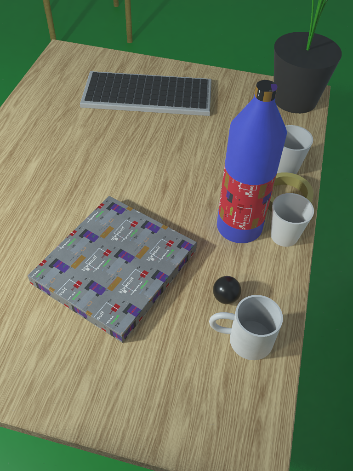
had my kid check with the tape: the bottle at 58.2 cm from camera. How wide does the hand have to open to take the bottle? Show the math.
Depth ≈ 58.2 cm (given)
Opposite edges: (226, 155), (277, 167)
Size in pixels = √((277 − 226)² + (167 − 155)²) = 52 px
Focal length ≈ 500 px
Physical size = depth × size in pixels / focal length = 58.2 × 52 / 500 = 6.1 cm
